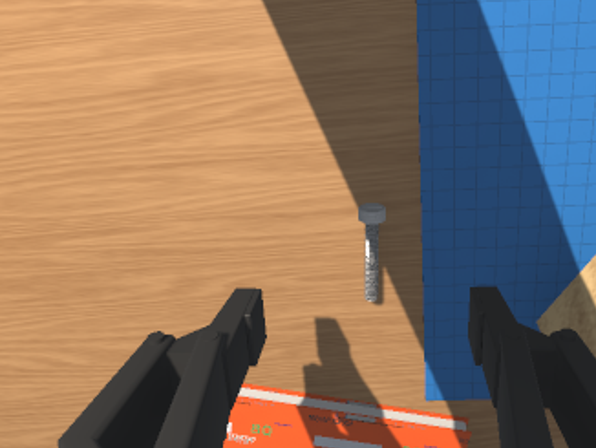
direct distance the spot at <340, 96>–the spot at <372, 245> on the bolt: 6.2 cm.
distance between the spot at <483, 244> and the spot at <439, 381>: 7.4 cm.
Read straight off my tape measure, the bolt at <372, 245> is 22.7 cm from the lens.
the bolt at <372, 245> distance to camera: 22.7 cm.
